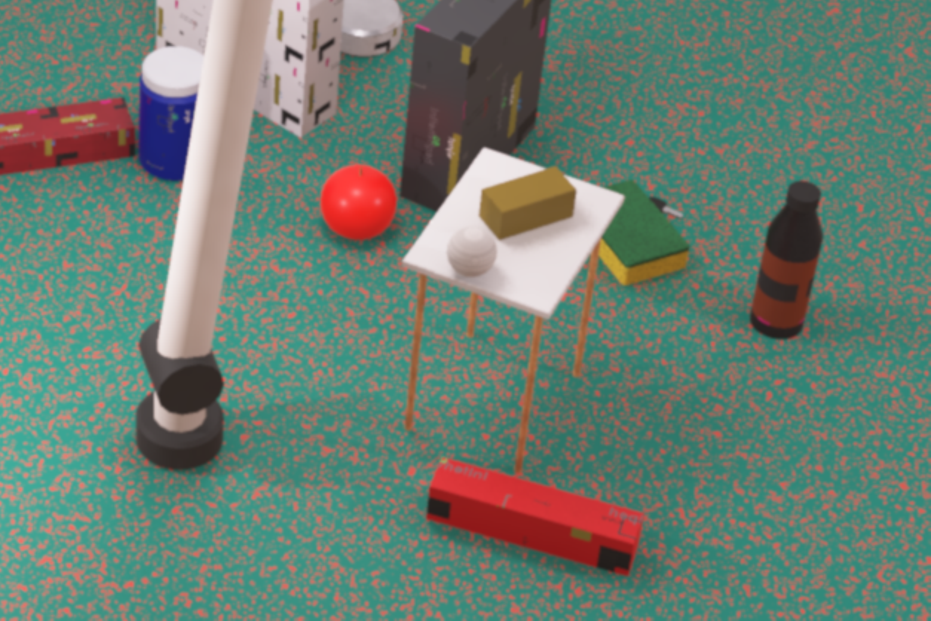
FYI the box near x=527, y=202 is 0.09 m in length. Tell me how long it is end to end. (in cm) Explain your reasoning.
Actual size = 9.0 cm, as given
So the length is 9.0 cm.
